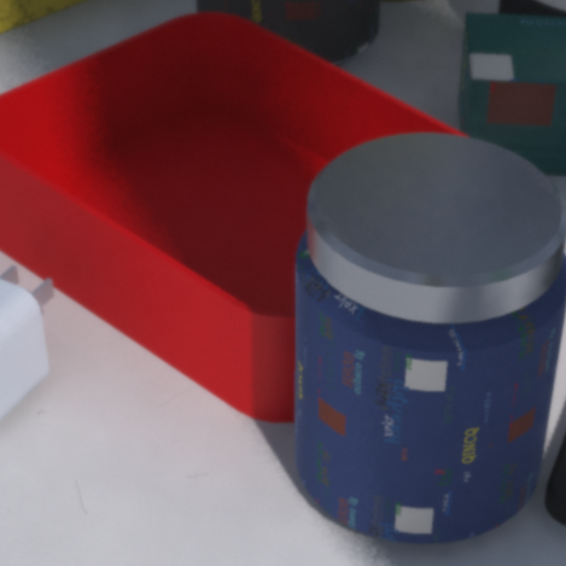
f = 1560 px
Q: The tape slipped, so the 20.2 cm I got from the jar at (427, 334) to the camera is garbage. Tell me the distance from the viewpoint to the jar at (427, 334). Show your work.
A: True size ~ 7.0 cm
Edges: (296, 338), (561, 338)
Size in the image = 561 - 296 = 265 px
Distance = focal length * true size / size in the image = 1560 * 7.0 / 265 = 41.2 cm
